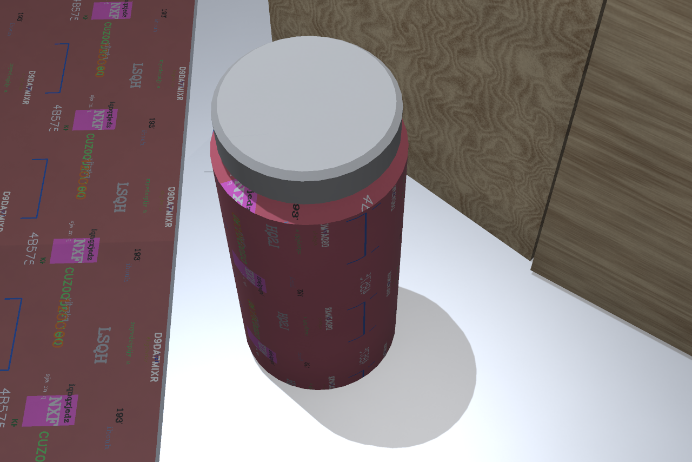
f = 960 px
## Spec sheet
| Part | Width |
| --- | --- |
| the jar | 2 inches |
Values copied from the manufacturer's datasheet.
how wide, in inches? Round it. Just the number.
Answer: 2
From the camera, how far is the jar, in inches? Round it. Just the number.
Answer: 10
